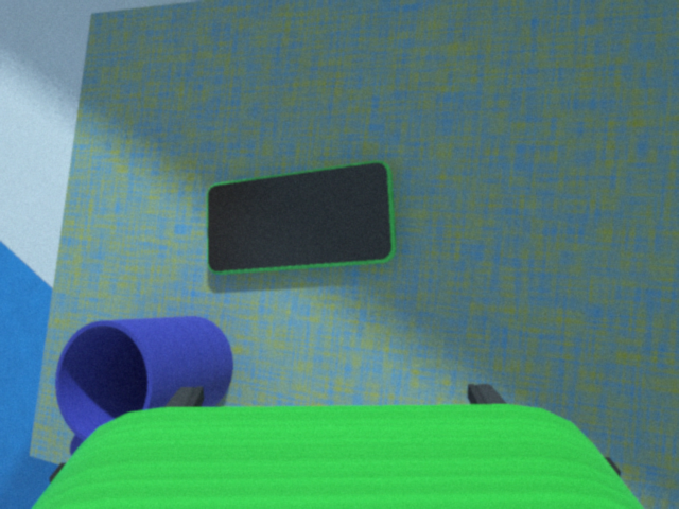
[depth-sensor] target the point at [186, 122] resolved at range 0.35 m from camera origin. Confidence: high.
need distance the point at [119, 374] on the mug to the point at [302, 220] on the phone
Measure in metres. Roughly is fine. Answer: 0.15
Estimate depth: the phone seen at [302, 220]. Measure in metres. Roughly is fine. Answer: 0.3
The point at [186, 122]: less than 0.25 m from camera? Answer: no
